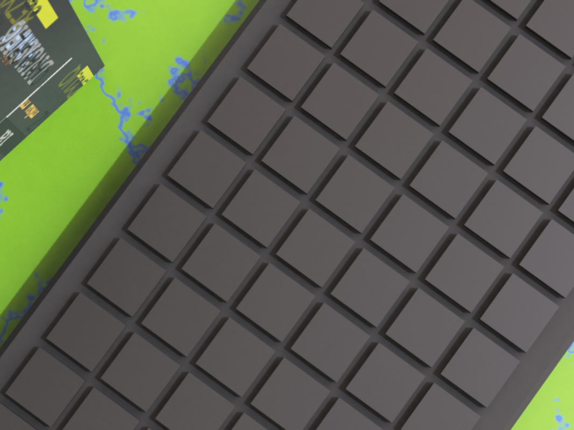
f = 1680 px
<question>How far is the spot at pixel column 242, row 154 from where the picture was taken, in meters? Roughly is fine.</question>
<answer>approx. 0.48 m</answer>
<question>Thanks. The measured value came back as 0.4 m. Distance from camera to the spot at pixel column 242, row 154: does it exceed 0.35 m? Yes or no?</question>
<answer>yes</answer>
